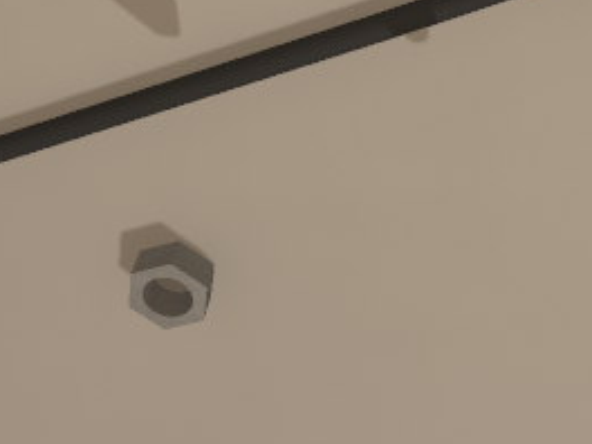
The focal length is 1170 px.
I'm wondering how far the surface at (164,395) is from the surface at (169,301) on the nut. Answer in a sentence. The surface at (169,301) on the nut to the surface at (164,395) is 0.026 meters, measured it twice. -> I get 0.026 meters.
